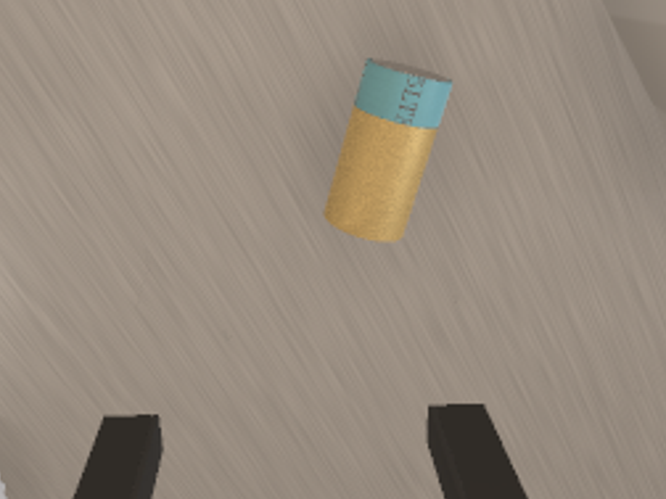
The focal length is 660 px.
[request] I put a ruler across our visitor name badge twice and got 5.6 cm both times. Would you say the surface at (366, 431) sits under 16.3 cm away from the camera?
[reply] no
